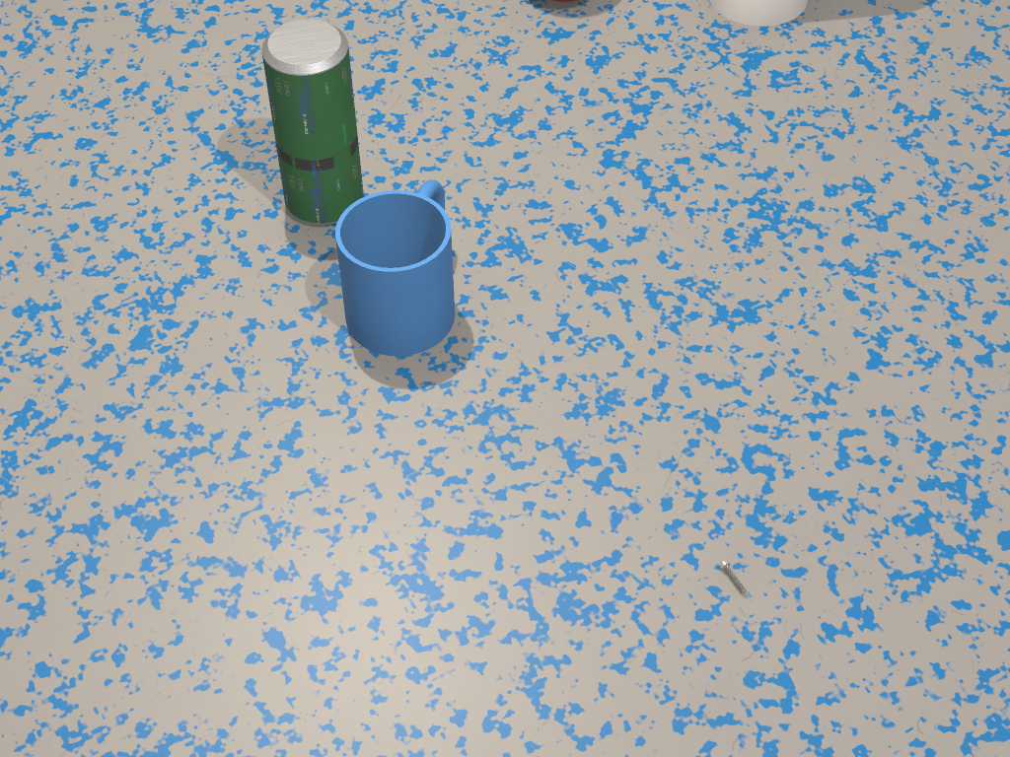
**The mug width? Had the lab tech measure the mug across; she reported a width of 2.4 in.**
2.4 in

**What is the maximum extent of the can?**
about 4.9 in

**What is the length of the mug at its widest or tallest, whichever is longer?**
about 3.6 in

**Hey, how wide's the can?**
about 1.8 in

